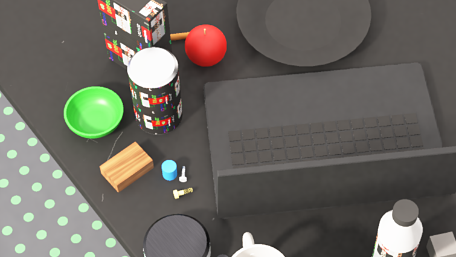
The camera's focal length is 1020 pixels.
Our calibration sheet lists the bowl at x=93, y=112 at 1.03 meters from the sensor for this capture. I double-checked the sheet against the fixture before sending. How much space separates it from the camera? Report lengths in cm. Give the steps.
Distance: about 103.0 cm (your figure)
There's nothing to calculate: the depth is 103.0 cm.
